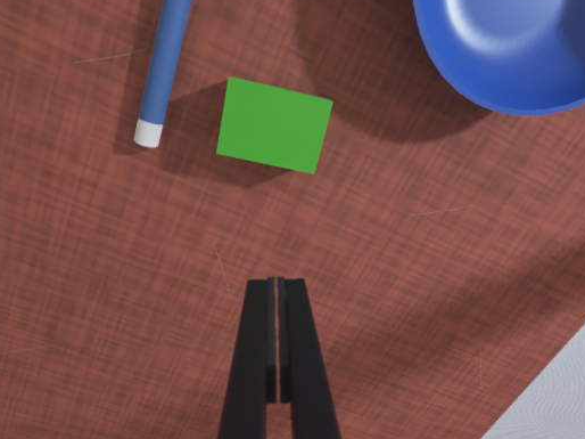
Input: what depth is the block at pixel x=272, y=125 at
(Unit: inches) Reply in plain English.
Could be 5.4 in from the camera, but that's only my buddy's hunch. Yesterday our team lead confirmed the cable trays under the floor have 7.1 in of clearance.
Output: The block at pixel x=272, y=125 has a depth from the camera of 7.4 in.
